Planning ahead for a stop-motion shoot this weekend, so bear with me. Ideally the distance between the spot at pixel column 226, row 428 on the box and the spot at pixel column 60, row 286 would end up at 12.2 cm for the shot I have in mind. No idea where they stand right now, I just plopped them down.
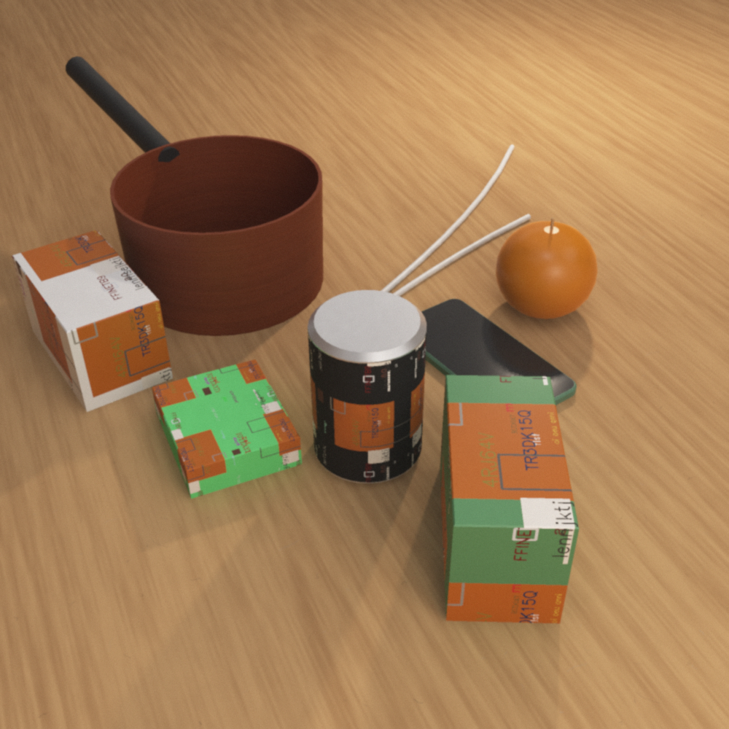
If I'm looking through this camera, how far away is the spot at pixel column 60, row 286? About 67.8 cm
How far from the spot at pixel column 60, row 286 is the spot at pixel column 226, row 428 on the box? About 17 cm
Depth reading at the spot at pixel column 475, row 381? About 57.6 cm
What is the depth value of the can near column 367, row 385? About 56.4 cm
